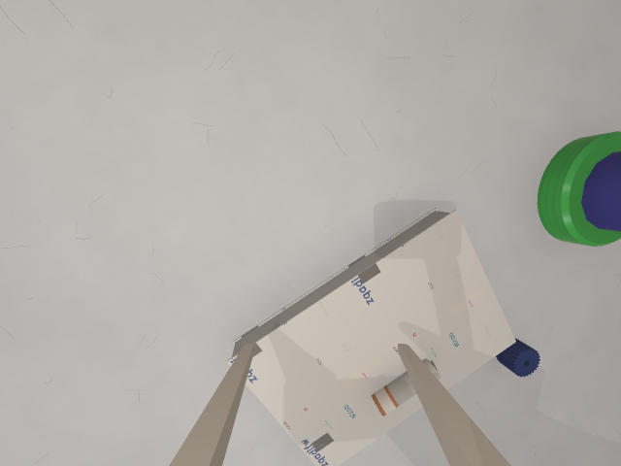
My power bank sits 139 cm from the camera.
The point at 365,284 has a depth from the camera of 17 cm.
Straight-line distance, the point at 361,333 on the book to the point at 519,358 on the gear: 15 cm.
